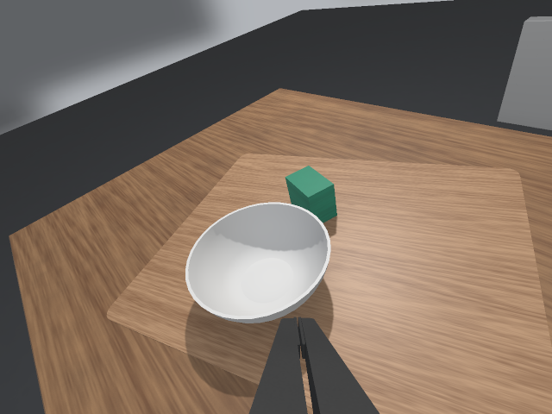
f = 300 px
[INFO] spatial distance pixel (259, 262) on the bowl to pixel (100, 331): 0.19 m.
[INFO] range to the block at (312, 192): 0.36 m.
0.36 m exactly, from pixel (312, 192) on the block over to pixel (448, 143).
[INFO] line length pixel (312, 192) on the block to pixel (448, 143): 0.36 m.
